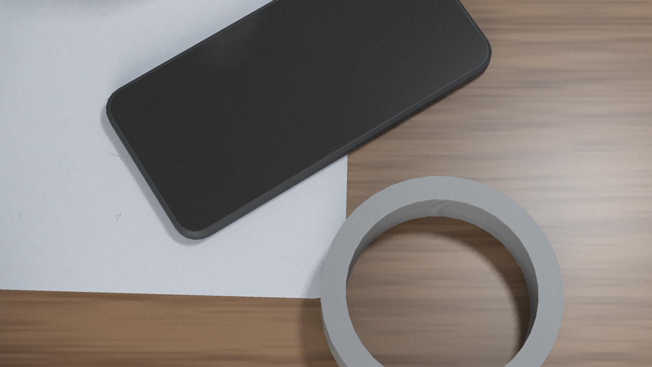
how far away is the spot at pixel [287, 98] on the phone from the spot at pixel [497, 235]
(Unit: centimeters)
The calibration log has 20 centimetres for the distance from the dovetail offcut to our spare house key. 10.5
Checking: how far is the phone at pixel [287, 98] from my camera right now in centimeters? 59.7
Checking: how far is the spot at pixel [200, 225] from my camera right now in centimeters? 58
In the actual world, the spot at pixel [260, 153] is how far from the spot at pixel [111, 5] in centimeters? 9.8
